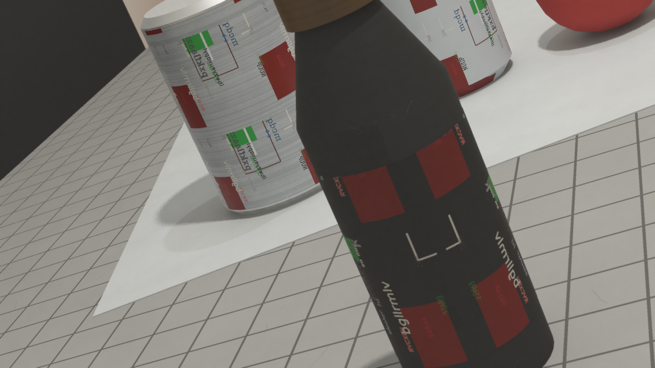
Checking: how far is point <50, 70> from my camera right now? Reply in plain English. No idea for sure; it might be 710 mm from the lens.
In camera coordinates, point <50, 70> has a depth of 1342 mm.

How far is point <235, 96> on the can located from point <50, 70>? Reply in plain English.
The distance from point <235, 96> on the can to point <50, 70> is 796 mm.

